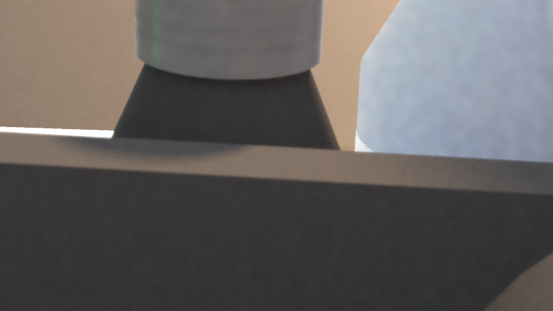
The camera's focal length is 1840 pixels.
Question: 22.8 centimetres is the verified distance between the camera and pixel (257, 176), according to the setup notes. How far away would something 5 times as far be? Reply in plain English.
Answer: It works out to 114 centimetres.

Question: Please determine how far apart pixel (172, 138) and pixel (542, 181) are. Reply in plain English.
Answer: It comes to 5.9 centimetres.

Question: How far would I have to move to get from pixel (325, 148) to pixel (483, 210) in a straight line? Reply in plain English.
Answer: It comes to 4.8 centimetres.

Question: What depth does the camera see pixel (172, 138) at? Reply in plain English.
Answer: Depth: 26.4 centimetres.

